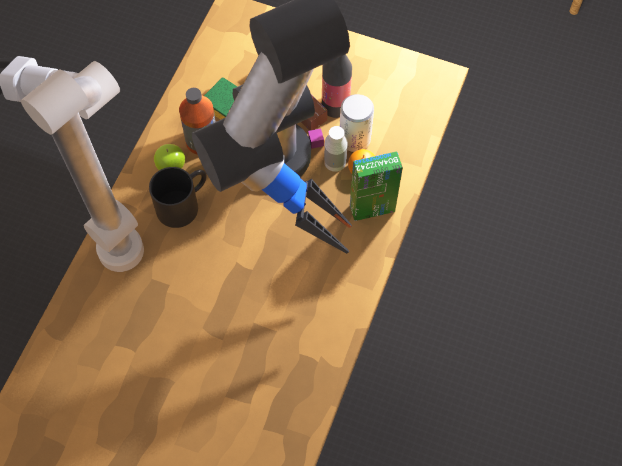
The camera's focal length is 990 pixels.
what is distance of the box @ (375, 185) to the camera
The box @ (375, 185) sits about 1.86 meters away.
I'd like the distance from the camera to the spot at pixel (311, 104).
About 1.84 meters from the camera.
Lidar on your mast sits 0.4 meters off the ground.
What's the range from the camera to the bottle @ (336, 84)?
Approximately 1.97 meters.
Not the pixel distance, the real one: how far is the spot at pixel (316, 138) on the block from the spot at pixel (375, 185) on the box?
~0.23 meters
